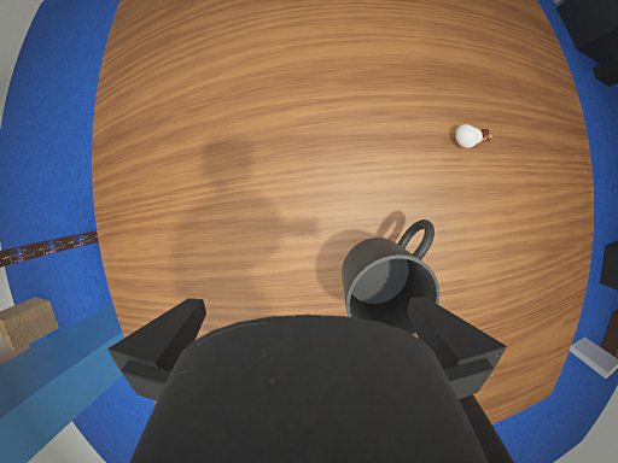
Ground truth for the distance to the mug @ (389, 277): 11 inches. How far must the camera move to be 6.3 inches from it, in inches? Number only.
4.7

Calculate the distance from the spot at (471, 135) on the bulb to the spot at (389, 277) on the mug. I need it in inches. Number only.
7.7

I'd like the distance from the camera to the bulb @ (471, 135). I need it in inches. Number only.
8.9

